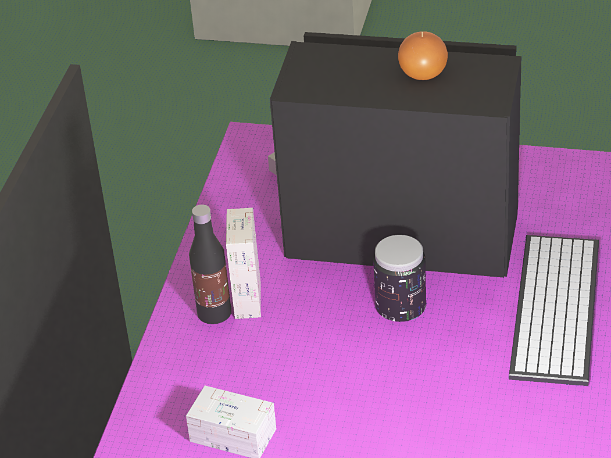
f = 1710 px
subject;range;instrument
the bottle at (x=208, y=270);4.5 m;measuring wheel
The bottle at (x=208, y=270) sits 4.5 m from the camera.
